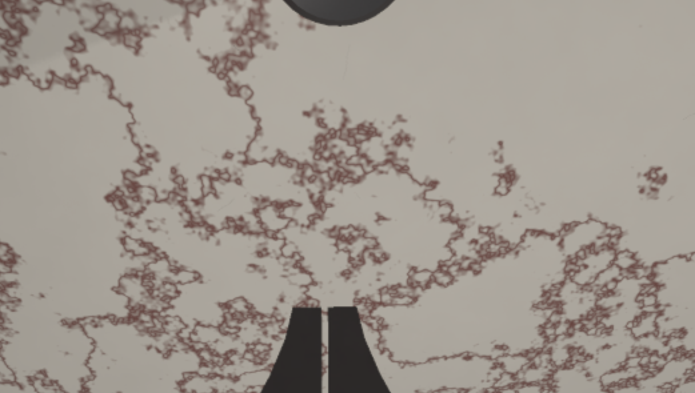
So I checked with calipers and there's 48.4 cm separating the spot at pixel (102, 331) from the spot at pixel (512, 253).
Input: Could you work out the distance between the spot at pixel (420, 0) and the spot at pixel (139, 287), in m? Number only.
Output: 0.429
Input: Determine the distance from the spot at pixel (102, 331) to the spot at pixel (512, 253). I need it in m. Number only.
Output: 0.484
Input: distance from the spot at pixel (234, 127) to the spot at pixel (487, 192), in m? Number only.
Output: 0.264
